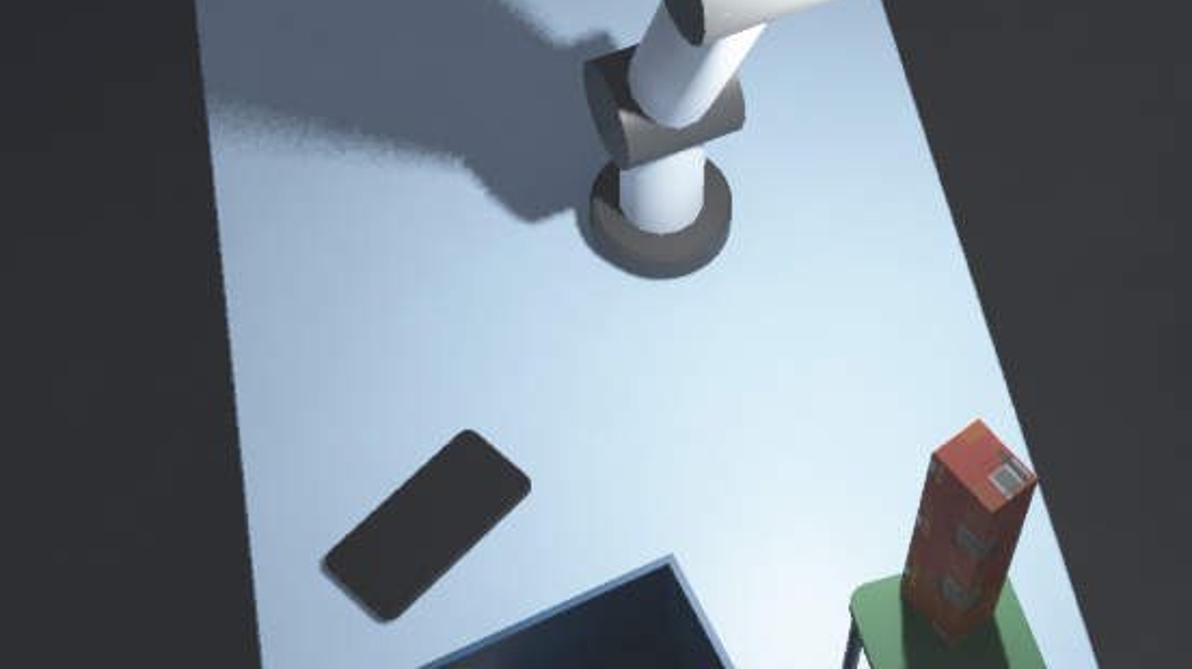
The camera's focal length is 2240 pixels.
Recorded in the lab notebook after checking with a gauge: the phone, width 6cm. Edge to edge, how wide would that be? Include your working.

Physical size ≈ 6.0 cm (given)
Answer: 6.0 cm
